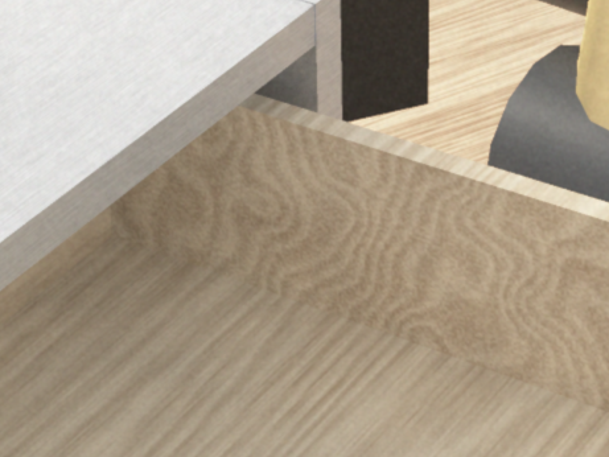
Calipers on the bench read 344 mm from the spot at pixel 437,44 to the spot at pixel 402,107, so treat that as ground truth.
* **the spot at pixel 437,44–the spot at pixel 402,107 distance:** 344 mm
